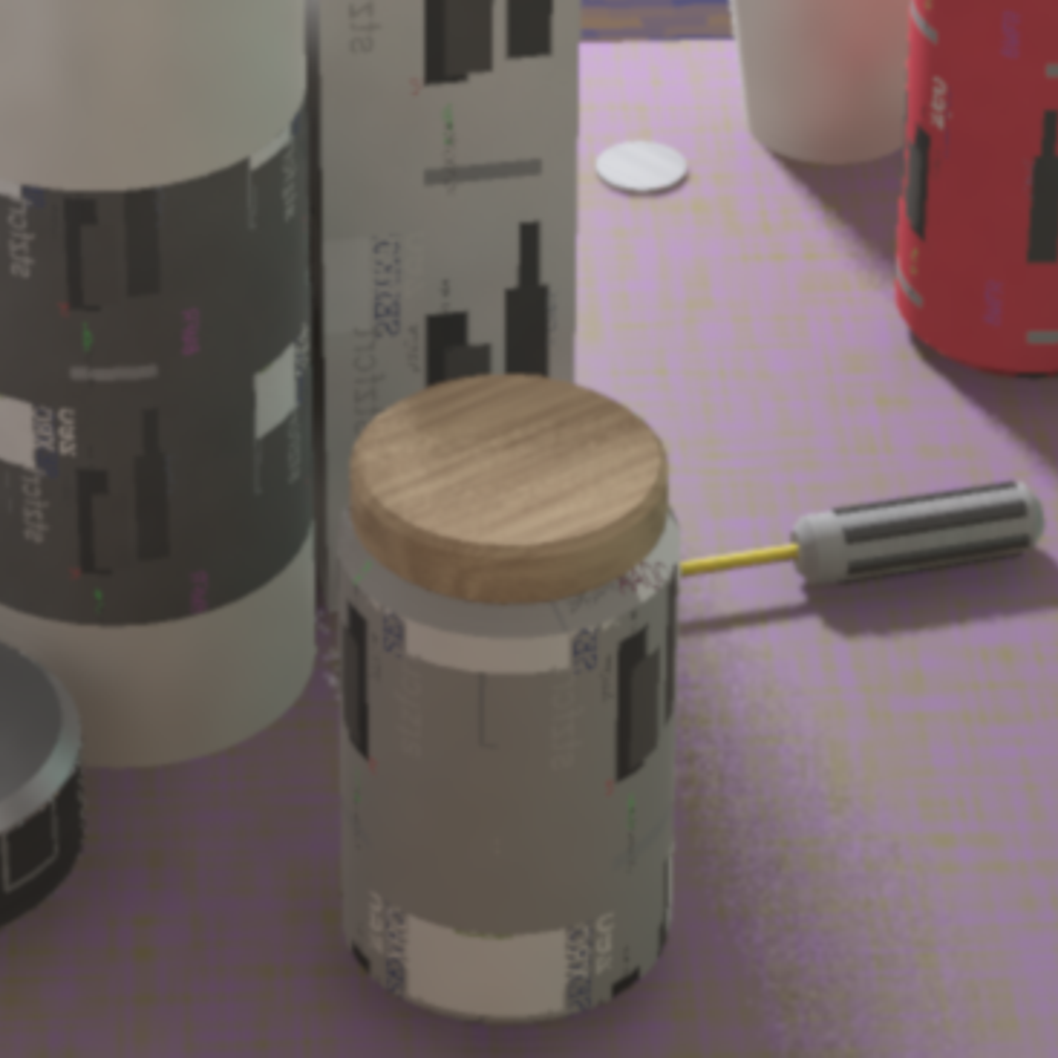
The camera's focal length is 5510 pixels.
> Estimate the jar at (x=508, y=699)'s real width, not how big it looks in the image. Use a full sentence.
The jar at (x=508, y=699) measures 7 centimeters across.
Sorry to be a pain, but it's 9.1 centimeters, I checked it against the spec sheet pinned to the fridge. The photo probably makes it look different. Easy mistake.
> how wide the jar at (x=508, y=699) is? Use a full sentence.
The physical width of the jar at (x=508, y=699) comes out to 9.1 centimeters.
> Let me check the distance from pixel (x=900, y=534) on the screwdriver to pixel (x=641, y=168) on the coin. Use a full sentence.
From pixel (x=900, y=534) on the screwdriver to pixel (x=641, y=168) on the coin it is 25.5 centimeters.
